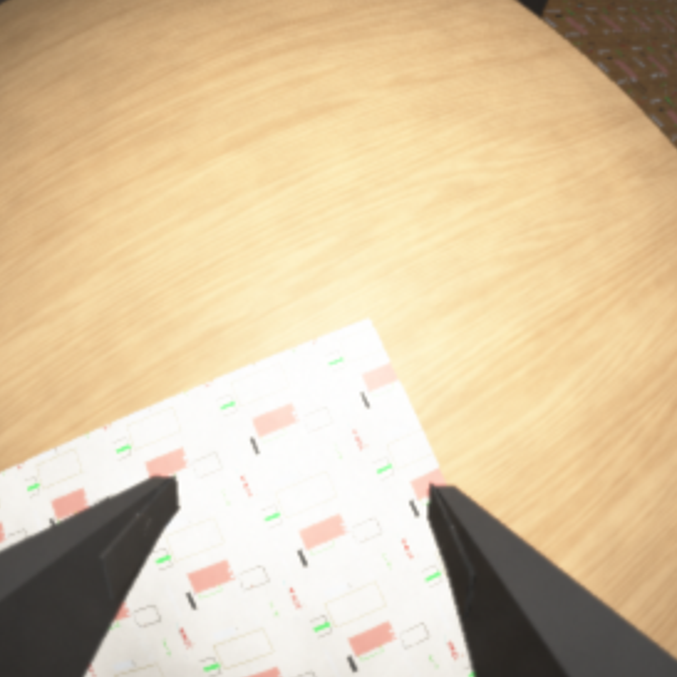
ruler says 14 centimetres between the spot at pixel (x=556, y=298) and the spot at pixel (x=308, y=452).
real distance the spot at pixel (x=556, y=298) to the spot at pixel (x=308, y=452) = 14 centimetres.
